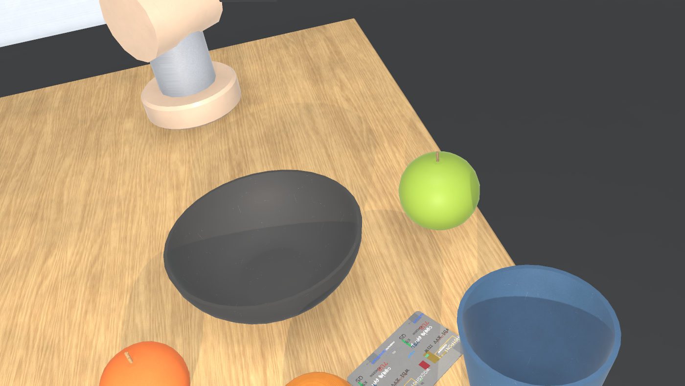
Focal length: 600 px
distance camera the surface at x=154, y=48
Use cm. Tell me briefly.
The depth at the surface at x=154, y=48 is 70 centimetres.
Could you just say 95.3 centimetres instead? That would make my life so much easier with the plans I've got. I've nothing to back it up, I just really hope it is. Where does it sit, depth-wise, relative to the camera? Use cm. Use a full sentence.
The distance between the lens and the surface at x=154, y=48 is 70 centimetres.
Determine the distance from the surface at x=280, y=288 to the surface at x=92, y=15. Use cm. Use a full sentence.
Between the surface at x=280, y=288 and the surface at x=92, y=15, the distance is 354.7 centimetres.
